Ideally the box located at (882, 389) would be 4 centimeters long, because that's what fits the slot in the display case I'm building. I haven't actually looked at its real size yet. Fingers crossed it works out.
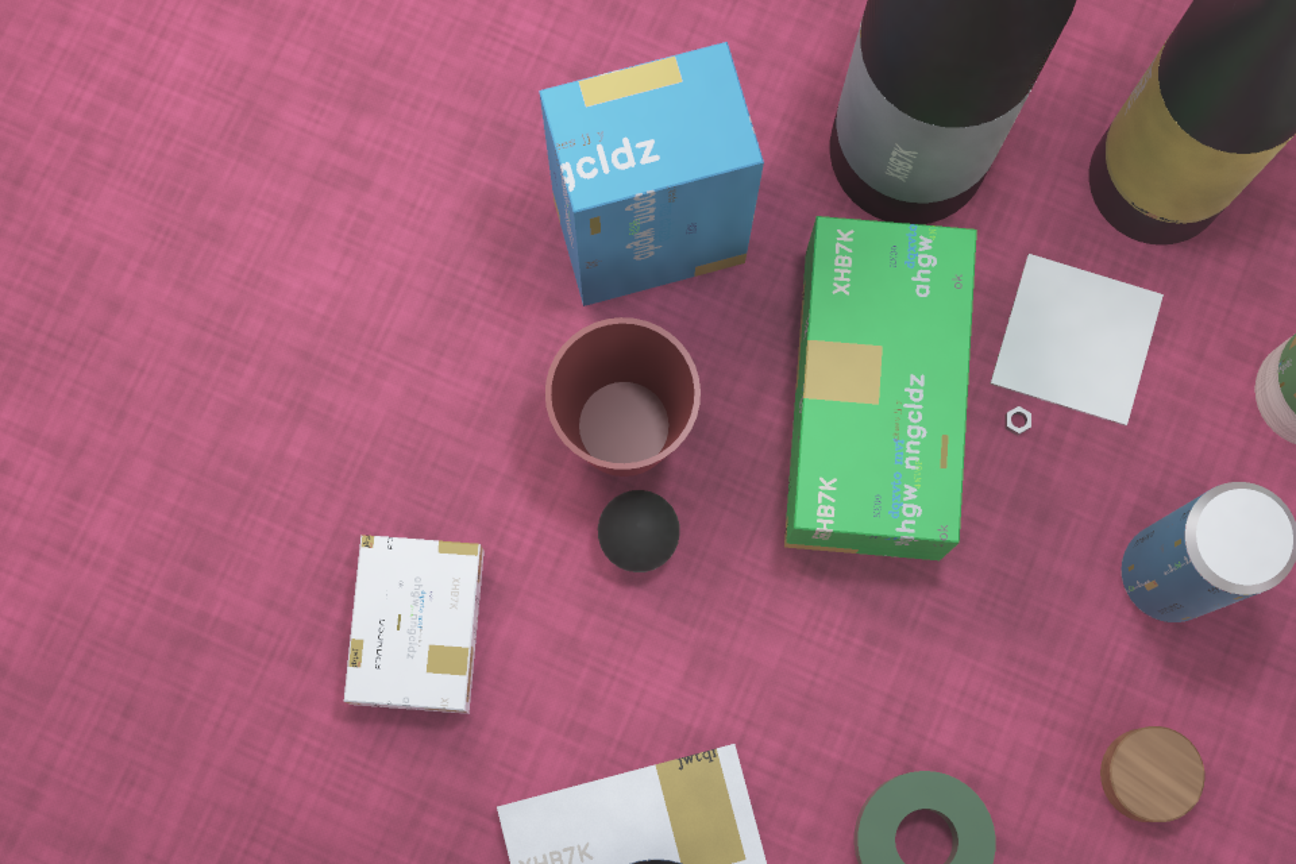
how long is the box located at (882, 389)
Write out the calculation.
Distance ≈ 102.6 cm
Endpoints: (870, 554), (895, 222)
Size in pixels = √((895 − 870)² + (554 − 222)²) = 333 px
Focal length ≈ 2000 px
True size = distance × size in pixels / focal length = 102.6 × 333 / 2000 = 17.1 cm
